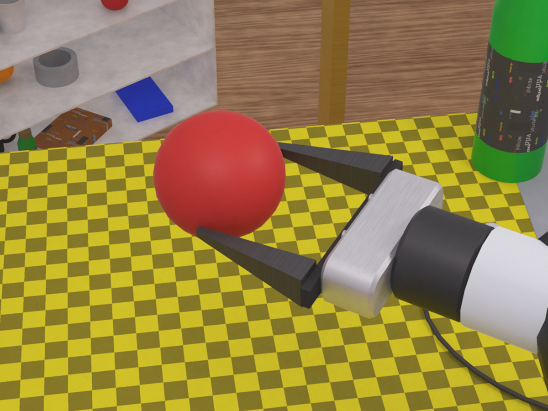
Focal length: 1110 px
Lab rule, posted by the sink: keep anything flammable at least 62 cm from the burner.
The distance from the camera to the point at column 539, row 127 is 112.2 cm.
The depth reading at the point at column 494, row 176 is 116.4 cm.
